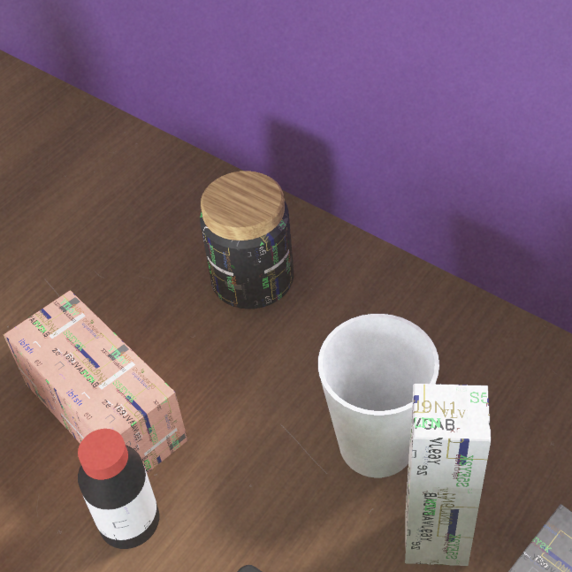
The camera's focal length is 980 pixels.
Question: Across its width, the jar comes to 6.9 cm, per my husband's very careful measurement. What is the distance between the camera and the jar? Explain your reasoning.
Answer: Real size = 6.9 cm (your figure)
Opposite edges: (204, 243), (290, 236)
Apparent size = sqrt((290 - 204)^2 + (243 - 236)^2) = 86 px
Distance from the camera = focal length * real size / apparent size = 980 * 6.9 / 86 = 78.6 cm
